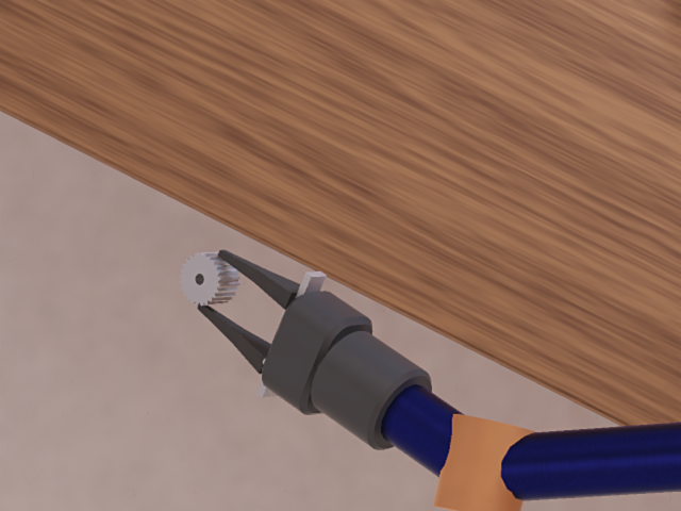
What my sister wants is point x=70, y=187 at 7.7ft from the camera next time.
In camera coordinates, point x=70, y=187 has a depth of 8.6ft.
